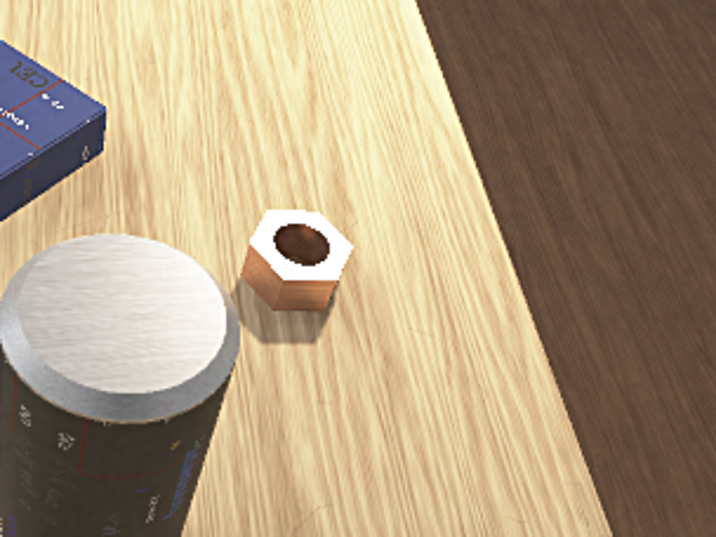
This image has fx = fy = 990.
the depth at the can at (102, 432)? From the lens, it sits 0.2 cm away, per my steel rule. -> About 0.204 metres, going by the photo. Is 0.2 cm a typo?
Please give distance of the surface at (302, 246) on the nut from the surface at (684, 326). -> about 1.344 metres
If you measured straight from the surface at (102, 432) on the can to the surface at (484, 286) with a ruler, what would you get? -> about 0.274 metres
